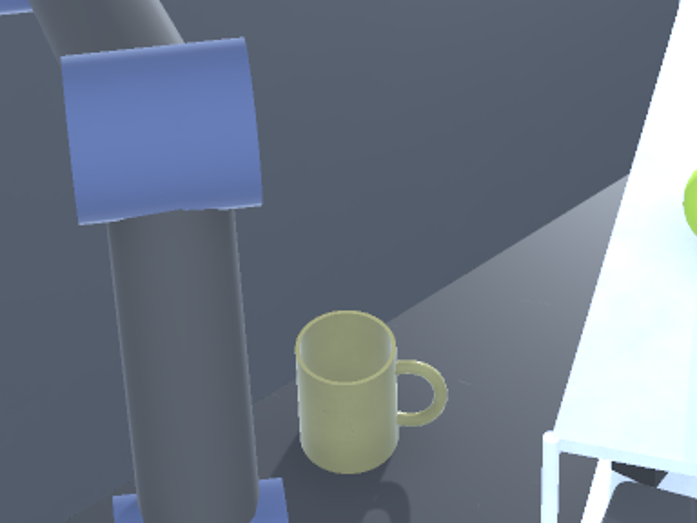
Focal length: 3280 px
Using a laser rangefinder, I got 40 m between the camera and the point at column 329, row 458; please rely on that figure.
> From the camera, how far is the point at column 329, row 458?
It looks closer to 2.39 m, so I'd double-check that 40 m.
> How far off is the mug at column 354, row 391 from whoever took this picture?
2.33 m
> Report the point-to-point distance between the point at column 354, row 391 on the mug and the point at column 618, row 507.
0.21 m
